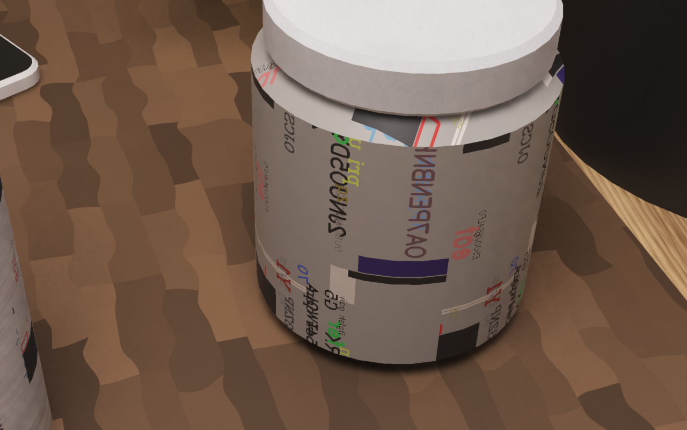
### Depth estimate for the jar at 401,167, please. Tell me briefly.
About 251 millimeters.

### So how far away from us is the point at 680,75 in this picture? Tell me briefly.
I'd estimate 333 millimeters.

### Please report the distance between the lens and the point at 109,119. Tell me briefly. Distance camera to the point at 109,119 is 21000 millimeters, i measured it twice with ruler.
Roughly 393 millimeters. The 21000 millimeters figure must have the wrong number or unit.

